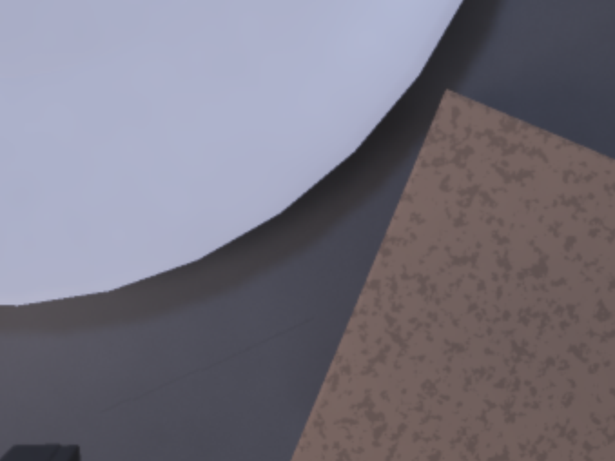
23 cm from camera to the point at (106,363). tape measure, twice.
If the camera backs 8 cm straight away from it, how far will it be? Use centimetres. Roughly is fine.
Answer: 31 cm
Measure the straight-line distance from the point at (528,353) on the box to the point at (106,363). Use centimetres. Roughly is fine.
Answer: 11 cm
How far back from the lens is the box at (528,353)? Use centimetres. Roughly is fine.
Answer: 17 cm
